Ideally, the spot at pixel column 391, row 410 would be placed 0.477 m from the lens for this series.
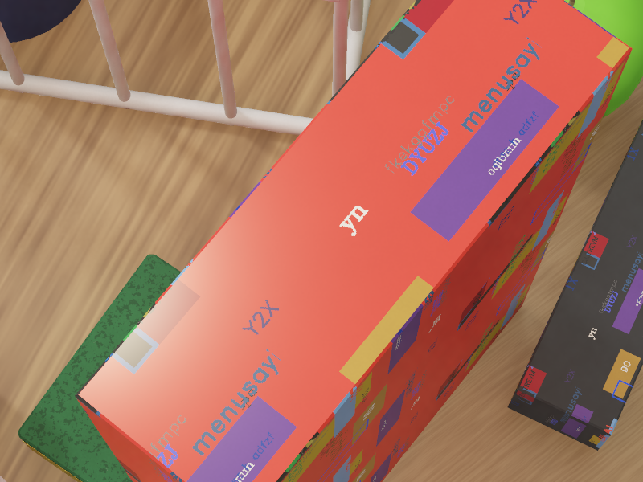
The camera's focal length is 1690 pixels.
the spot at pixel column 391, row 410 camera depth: 0.592 m
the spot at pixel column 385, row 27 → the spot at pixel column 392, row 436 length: 0.245 m
